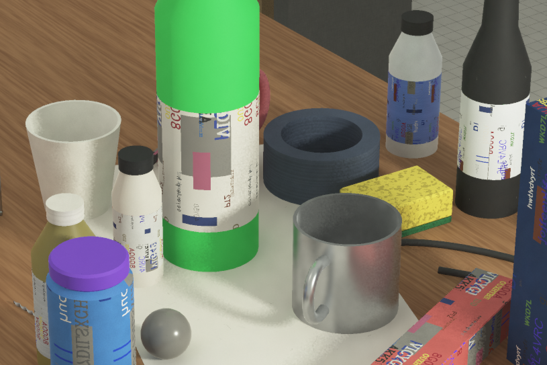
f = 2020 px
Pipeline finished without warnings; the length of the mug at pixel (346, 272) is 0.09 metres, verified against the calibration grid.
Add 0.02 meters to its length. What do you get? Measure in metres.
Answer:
0.11 meters
